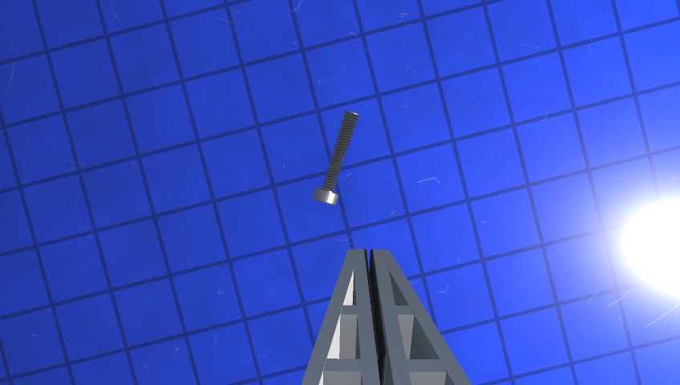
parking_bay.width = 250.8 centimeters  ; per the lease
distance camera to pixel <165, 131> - 39.3 centimeters
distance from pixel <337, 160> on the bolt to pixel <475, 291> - 14.9 centimeters
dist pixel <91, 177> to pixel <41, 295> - 10.1 centimeters
